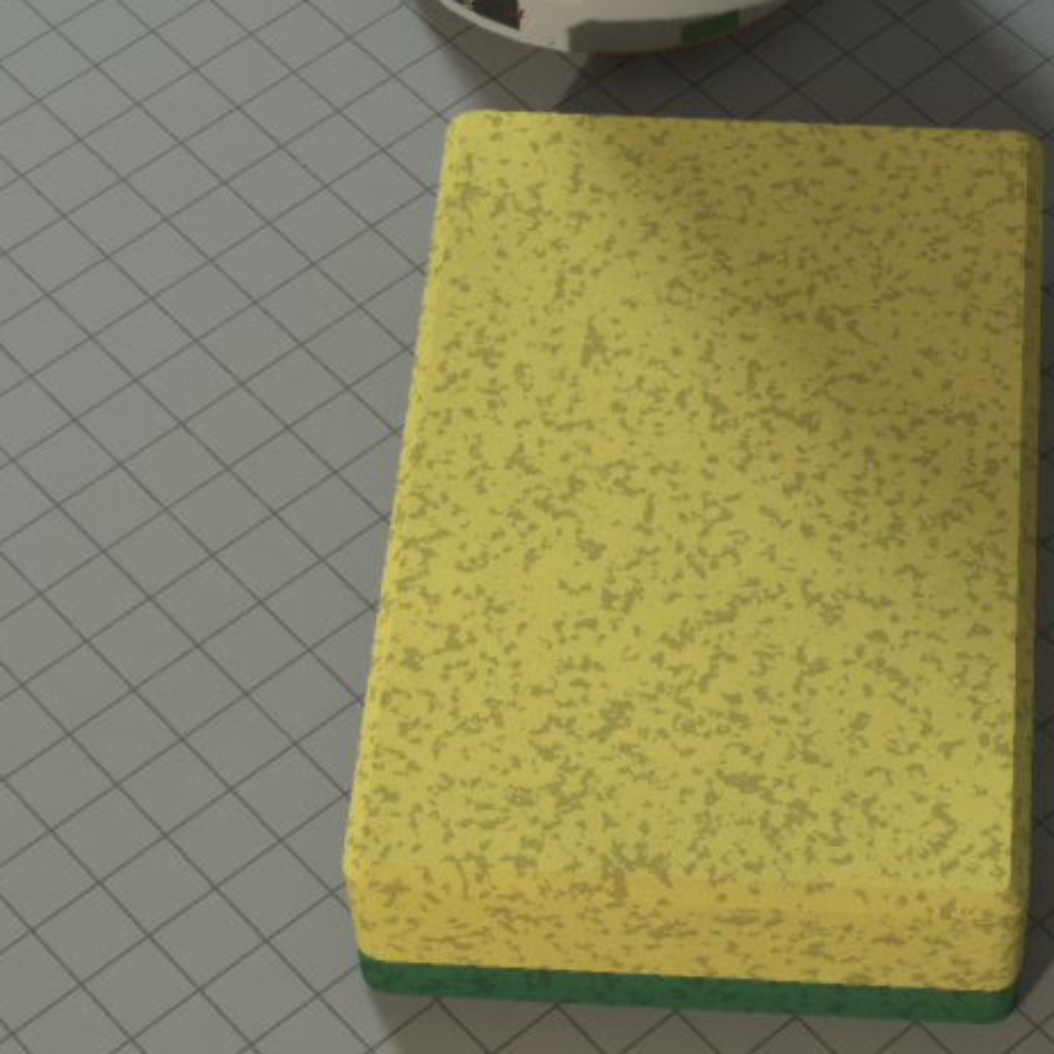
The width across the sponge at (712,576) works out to 7 cm.
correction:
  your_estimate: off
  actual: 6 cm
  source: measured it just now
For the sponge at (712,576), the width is 6 cm.
